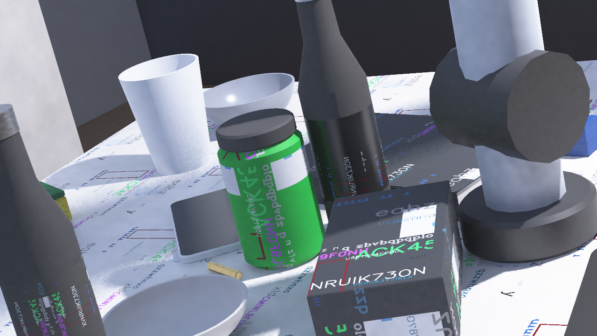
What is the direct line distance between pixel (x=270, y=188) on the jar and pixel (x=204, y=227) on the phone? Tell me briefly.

~0.162 metres

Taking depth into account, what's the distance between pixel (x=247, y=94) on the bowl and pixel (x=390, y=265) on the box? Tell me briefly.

approx 0.697 metres

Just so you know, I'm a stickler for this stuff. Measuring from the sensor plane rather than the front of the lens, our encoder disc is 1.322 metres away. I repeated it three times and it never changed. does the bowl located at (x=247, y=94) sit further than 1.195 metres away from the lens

yes

